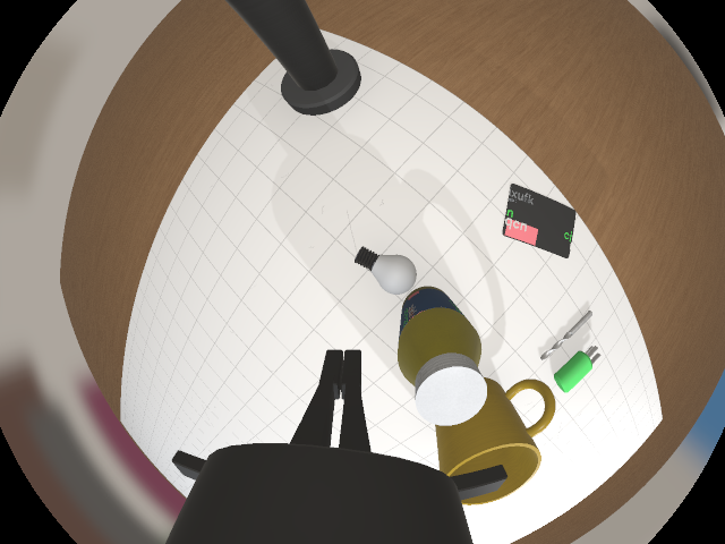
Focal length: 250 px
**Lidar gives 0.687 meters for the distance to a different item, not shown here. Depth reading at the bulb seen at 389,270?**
0.195 meters.

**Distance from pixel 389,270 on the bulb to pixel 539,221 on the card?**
0.161 meters.

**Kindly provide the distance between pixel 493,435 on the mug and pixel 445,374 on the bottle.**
0.113 meters.

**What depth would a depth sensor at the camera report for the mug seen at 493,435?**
0.133 meters.

